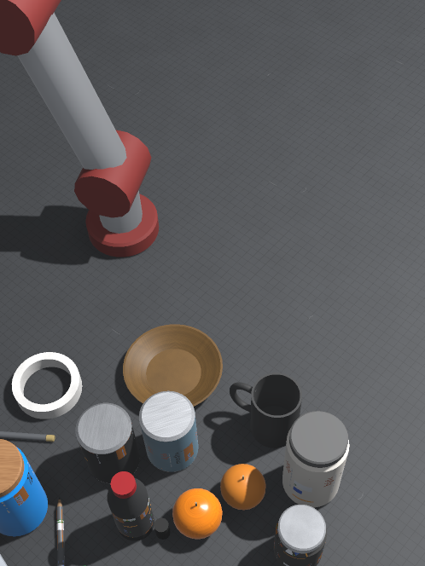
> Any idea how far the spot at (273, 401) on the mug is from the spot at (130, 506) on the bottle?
Close to 283 mm.
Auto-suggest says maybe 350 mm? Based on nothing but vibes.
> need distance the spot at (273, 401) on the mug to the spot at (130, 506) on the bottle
It comes to 283 mm.
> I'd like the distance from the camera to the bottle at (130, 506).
Looks like 1004 mm.
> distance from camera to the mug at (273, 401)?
I'd estimate 1188 mm.
